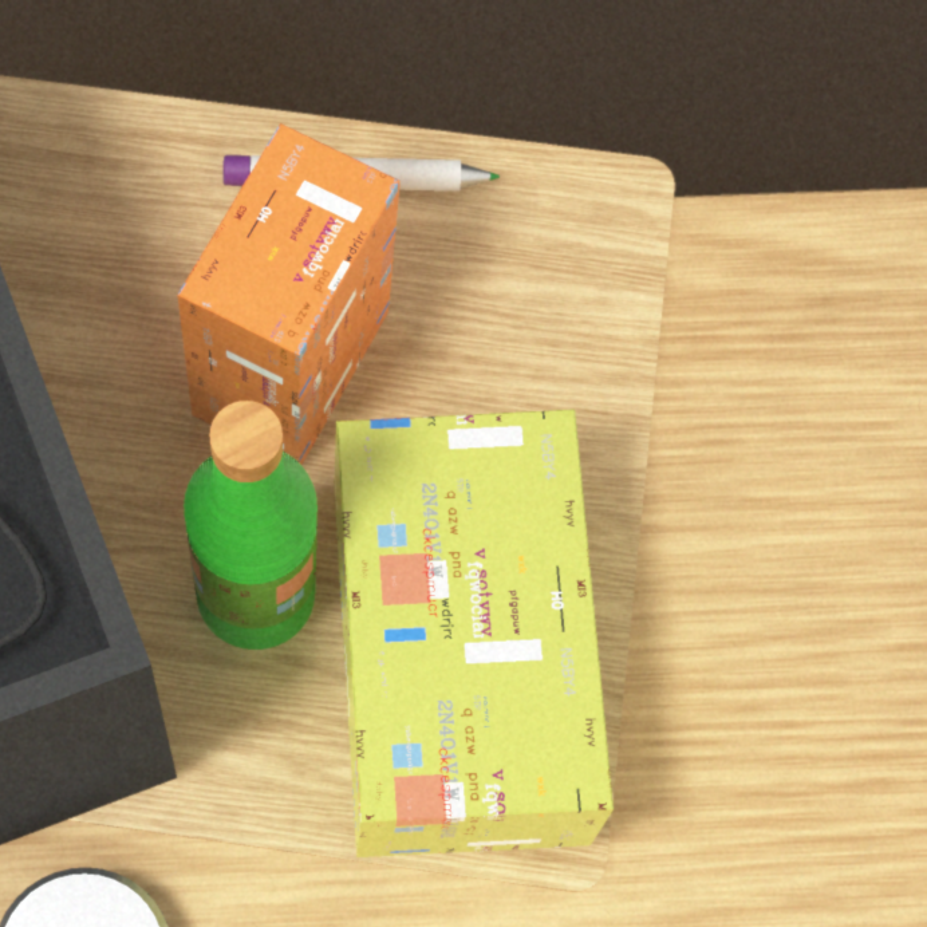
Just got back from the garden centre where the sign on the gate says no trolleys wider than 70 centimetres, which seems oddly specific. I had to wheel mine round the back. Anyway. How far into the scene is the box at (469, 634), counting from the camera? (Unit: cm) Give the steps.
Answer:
Real size ≈ 20.6 cm
Endpoints: (459, 416), (485, 849)
Apparent size = √((485 − 459)² + (849 − 416)²) = 434 px
Focal length ≈ 2390 px
Distance = focal length × real size ÷ apparent size = 2390 × 20.6 ÷ 434 = 113.4 cm
